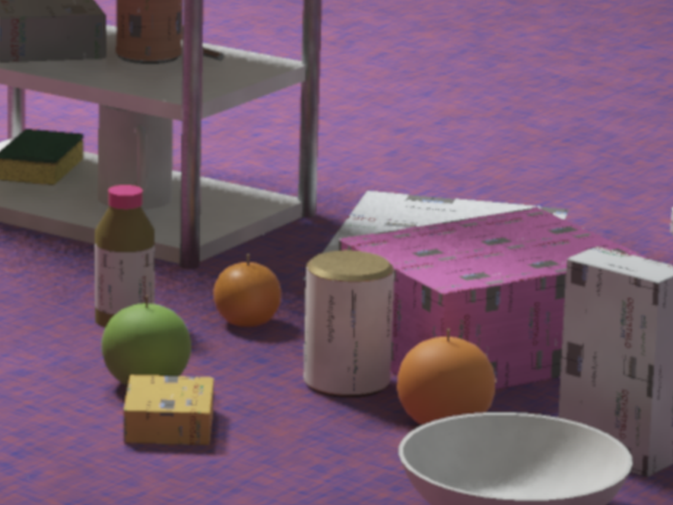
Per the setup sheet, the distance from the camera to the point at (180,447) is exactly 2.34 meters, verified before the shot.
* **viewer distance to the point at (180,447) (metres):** 2.34
